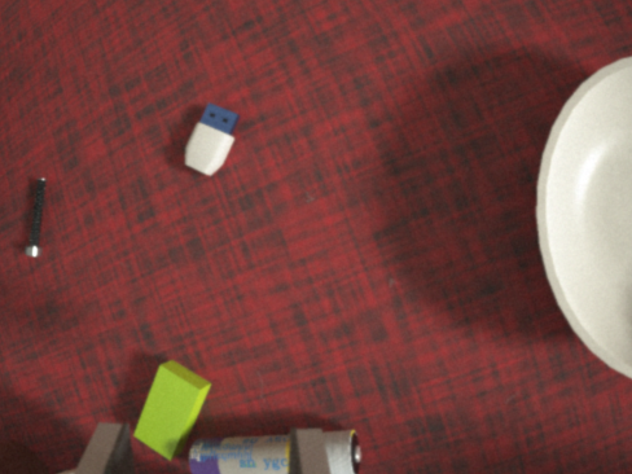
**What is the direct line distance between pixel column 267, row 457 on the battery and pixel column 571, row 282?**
4.9 inches

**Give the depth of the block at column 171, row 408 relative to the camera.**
7.1 inches

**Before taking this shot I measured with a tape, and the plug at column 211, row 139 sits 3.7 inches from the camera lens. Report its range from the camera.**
3.7 inches

